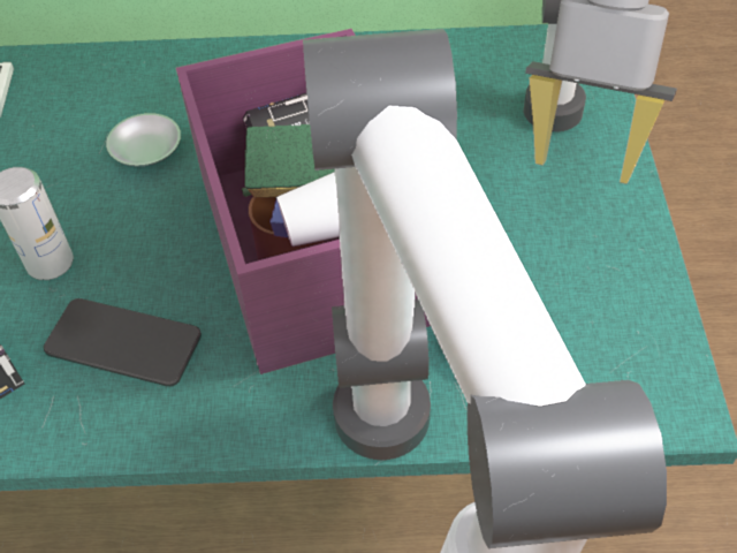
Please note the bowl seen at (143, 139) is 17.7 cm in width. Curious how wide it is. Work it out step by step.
Physical size = 17.7 cm, as given
No estimate is needed, so the answer is 17.7 cm.
